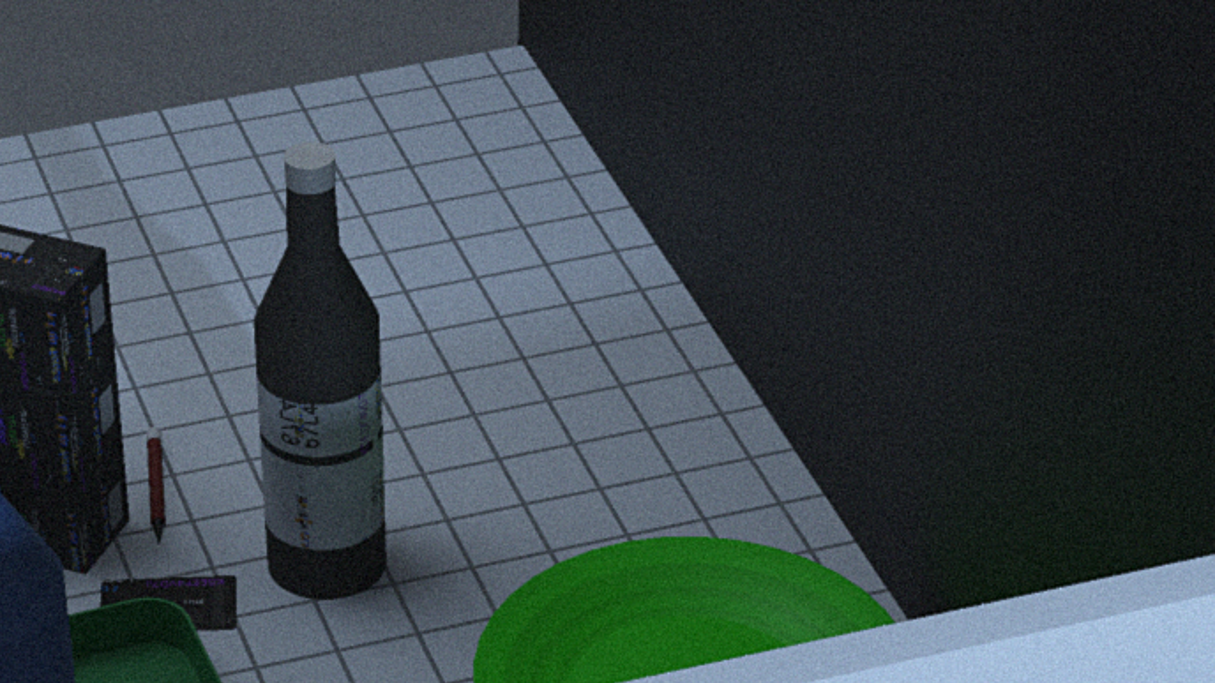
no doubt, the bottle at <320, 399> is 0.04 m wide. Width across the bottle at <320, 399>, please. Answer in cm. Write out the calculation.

True size ≈ 4.0 cm (given)
No estimate is needed, so the answer is 4.0 cm.
